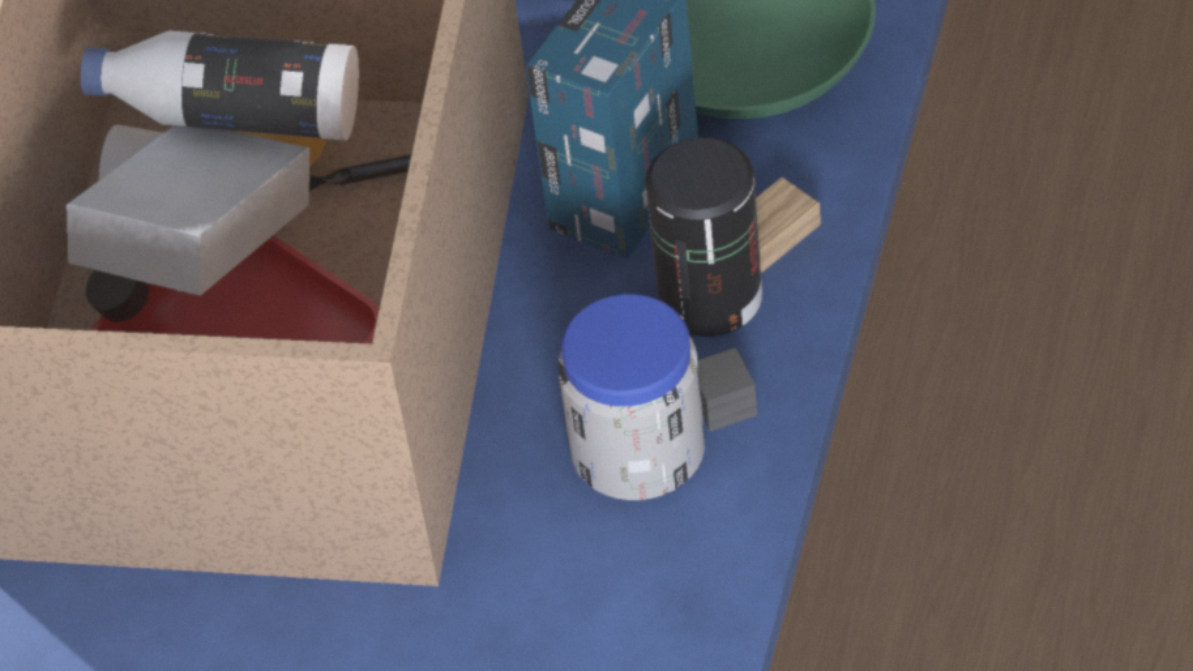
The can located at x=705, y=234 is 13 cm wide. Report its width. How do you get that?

Real size = 13.0 cm (given)
No estimate is needed, so the answer is 13.0 cm.
